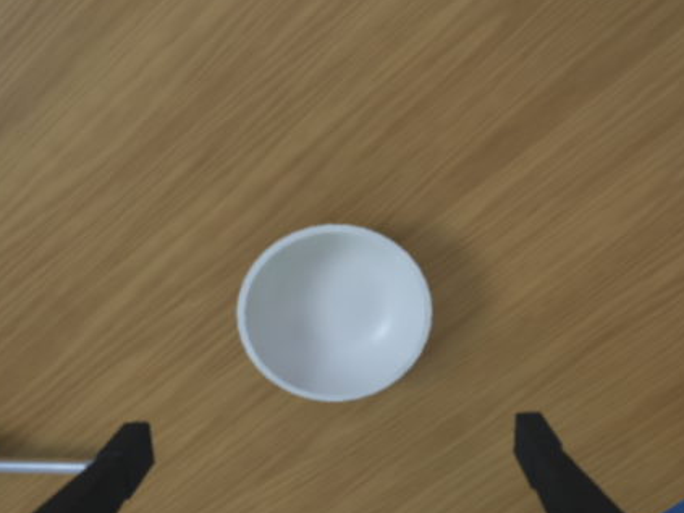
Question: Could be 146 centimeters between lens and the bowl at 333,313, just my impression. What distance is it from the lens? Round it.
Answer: About 24 centimeters.

